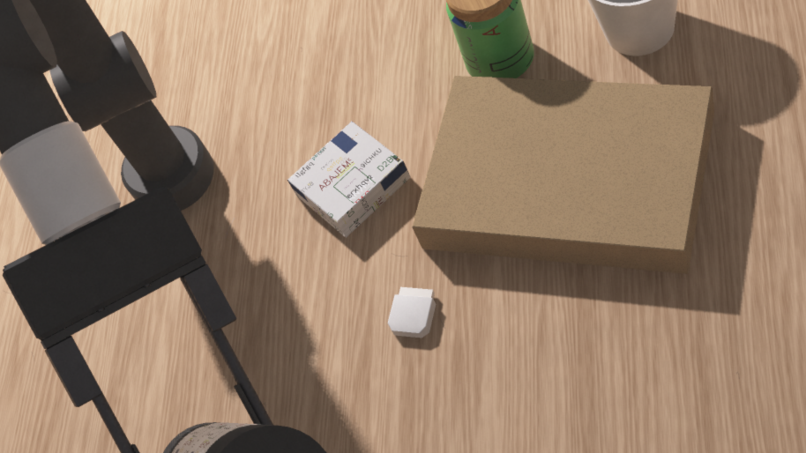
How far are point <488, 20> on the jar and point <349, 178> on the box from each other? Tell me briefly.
About 7.3in, straight-line.

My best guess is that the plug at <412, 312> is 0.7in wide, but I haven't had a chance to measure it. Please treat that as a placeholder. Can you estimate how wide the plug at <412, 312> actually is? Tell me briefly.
Looks like 1.4in.

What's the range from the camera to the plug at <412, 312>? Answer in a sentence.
It's roughly 43in from the lens.

